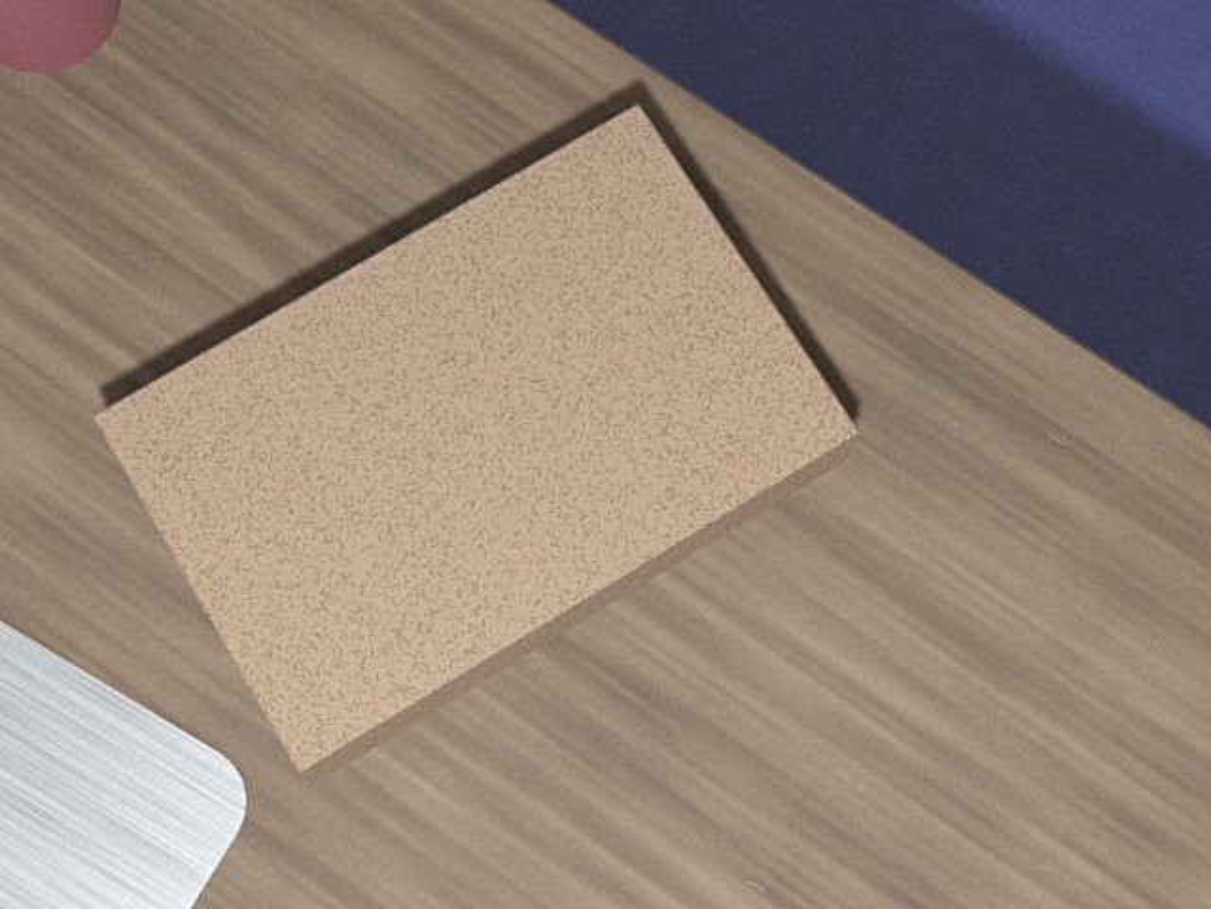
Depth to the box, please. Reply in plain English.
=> About 57.7 centimetres.
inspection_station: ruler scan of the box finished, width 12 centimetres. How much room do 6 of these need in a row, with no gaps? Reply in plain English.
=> Going by the figure you gave, it's 72 centimetres.
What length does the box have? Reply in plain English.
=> 18 centimetres.
